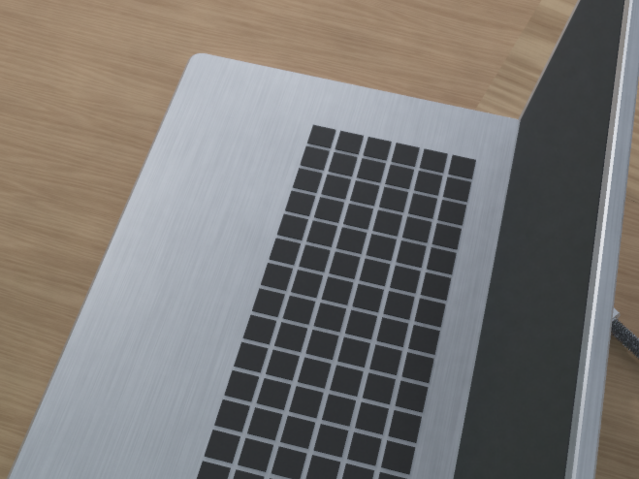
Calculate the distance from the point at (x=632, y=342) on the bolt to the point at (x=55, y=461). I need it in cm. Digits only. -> 33.9
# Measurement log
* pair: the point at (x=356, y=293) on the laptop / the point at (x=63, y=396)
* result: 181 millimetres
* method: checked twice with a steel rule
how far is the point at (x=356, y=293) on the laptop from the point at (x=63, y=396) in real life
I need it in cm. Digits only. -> 18.1
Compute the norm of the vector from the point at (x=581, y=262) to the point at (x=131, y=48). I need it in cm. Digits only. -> 43.6
